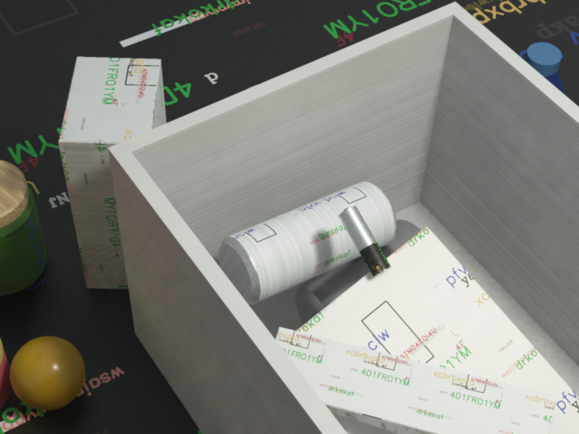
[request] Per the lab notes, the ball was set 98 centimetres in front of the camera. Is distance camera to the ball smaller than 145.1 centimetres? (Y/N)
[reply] Y.
